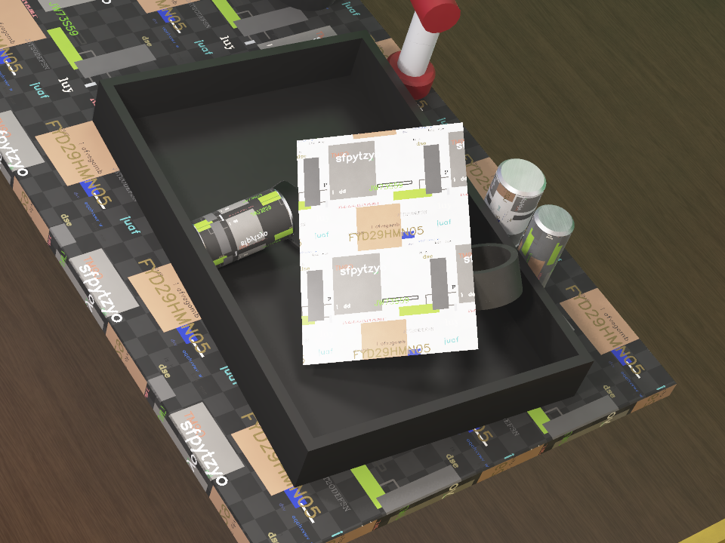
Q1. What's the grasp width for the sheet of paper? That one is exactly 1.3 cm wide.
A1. That 1.3 cm doesn't fit this picture. I'd estimate 21 cm.

